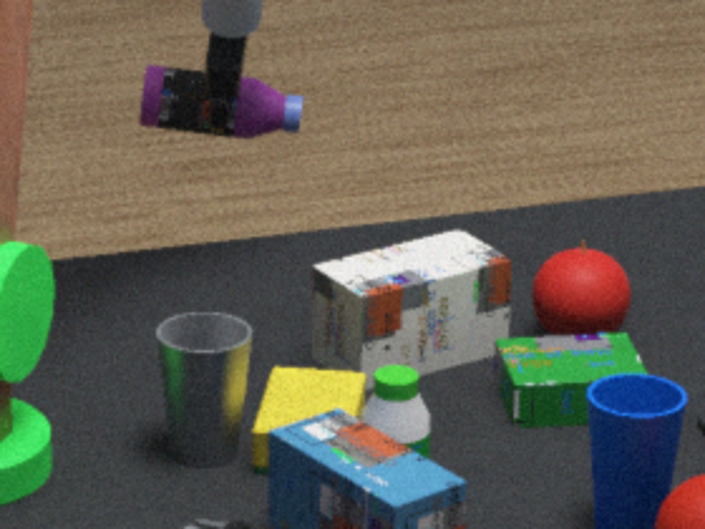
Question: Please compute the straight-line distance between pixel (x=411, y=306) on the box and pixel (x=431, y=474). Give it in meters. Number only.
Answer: 0.3

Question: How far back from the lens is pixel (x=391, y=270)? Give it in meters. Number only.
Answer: 2.47

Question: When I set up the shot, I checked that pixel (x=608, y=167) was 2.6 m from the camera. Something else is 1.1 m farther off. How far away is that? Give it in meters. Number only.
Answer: 3.7

